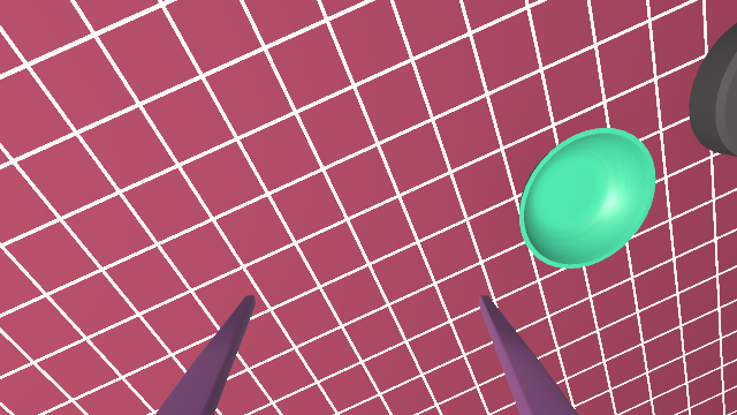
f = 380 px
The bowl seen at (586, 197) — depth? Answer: 9.9 in
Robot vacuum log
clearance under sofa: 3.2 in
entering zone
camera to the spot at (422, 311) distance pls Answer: 10.5 in
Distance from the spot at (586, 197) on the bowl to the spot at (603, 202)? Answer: 0.5 in
